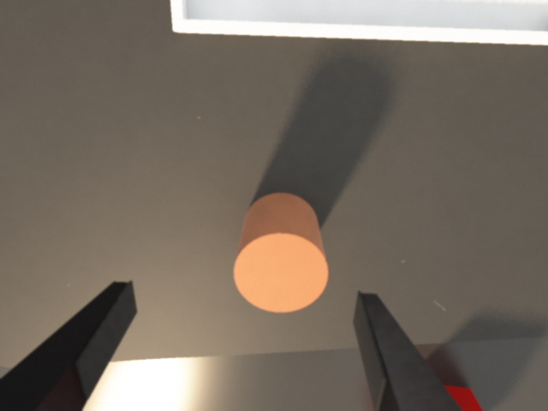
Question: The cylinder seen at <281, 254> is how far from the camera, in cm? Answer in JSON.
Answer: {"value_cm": 14.5}

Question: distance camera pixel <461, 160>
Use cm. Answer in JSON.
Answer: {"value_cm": 17.4}

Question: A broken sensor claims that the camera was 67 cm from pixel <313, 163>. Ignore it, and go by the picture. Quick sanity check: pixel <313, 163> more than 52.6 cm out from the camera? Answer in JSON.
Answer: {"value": false}

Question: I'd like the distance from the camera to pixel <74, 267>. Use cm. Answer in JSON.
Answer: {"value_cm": 20.3}

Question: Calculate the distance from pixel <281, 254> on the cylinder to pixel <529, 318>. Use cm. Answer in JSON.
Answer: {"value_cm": 17.2}

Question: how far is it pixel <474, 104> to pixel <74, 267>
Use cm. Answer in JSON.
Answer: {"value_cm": 22.8}

